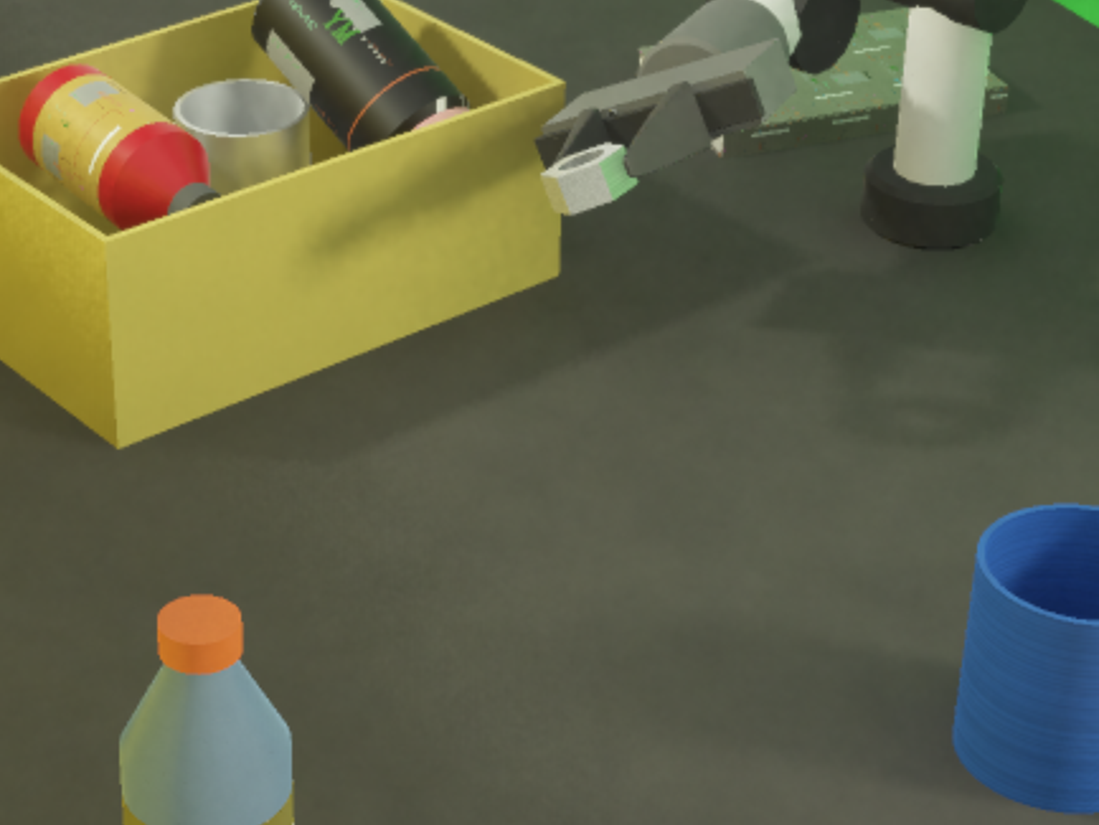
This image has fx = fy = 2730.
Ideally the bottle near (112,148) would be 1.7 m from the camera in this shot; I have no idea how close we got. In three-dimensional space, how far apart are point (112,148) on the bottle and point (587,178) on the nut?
0.26 m
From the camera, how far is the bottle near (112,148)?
1.43 m
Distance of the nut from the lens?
1.33 m
